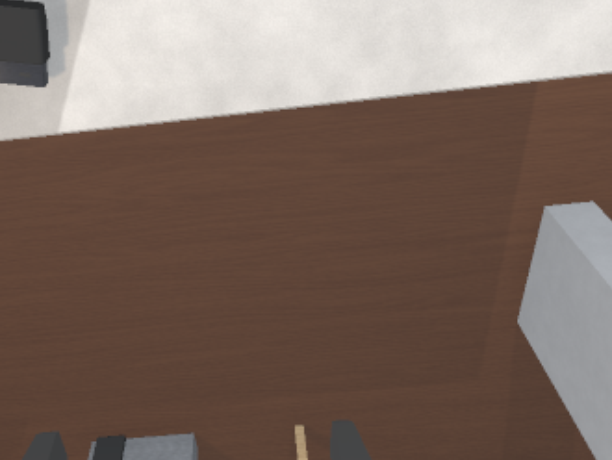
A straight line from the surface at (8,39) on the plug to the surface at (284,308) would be 1.417 m long.
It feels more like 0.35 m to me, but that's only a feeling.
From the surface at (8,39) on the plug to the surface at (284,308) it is 1.417 m.
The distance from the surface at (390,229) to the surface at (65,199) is 0.814 m.
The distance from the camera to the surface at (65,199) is 1.352 m.
